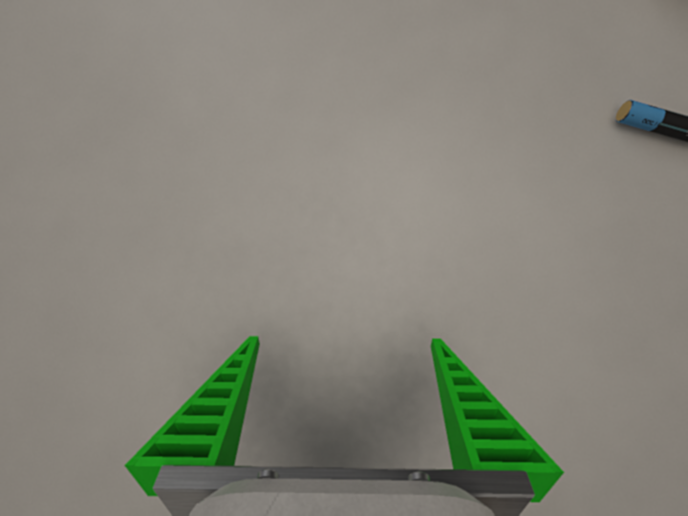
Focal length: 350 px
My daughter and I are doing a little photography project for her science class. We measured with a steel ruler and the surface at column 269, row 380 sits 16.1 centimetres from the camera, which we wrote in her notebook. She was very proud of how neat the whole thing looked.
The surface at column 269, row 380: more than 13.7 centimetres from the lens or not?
Yes.
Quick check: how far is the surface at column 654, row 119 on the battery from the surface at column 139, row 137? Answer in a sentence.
The vector from the surface at column 654, row 119 on the battery to the surface at column 139, row 137 has a length of 23.3 centimetres.
